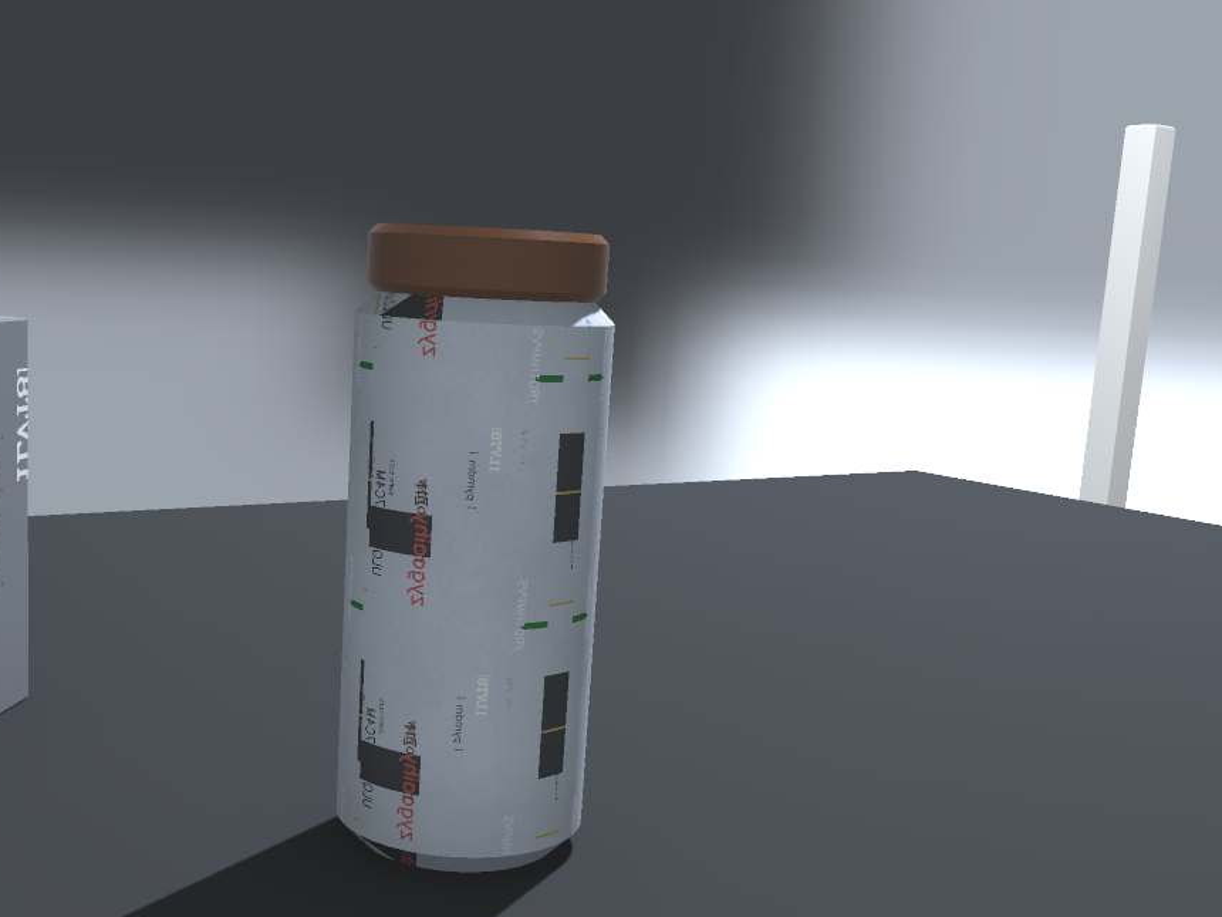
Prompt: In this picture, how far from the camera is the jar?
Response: 33.5 centimetres

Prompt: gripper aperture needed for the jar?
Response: 5.7 centimetres

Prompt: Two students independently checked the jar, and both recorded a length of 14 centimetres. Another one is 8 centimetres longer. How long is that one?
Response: 22 centimetres

